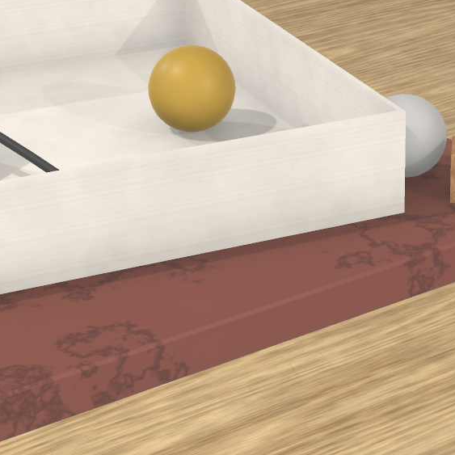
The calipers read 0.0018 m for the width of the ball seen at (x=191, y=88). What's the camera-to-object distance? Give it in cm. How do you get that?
0.0018 m can't be right, so I'll go by the picture.
Real size ≈ 6.5 cm
Edge pixels: (148, 88), (234, 88)
Size in the image = 234 - 148 = 86 px
Focal length ≈ 1860 px
Distance = focal length × real size / size in the image = 1860 × 6.5 / 86 = 140.6 cm
